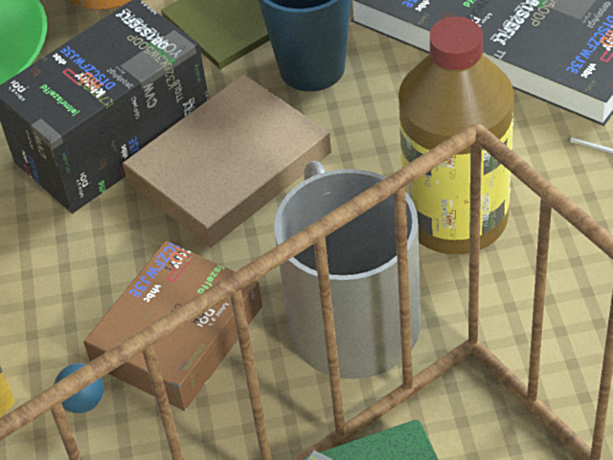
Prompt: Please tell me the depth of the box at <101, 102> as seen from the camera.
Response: 96.2 centimetres

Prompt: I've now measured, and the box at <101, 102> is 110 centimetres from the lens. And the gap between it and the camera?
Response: 110 centimetres

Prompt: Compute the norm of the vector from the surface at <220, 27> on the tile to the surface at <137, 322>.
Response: 31.8 centimetres

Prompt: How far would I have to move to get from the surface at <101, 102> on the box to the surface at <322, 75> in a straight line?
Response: 18.7 centimetres

